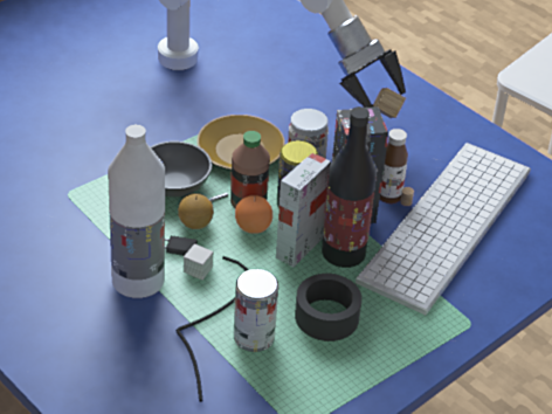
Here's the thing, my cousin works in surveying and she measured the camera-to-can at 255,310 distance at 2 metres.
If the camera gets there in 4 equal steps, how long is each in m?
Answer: 0.5 metres
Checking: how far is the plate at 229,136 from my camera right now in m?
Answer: 2.5 metres
